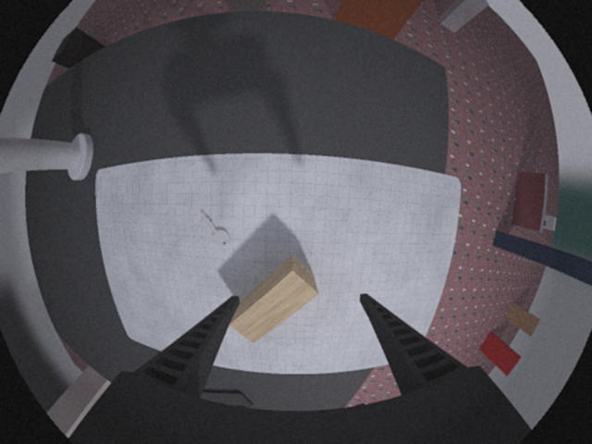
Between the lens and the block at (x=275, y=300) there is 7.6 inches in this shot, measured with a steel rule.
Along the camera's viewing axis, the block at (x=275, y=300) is 7.6 inches out.
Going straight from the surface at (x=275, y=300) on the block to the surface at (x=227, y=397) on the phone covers 13 inches.
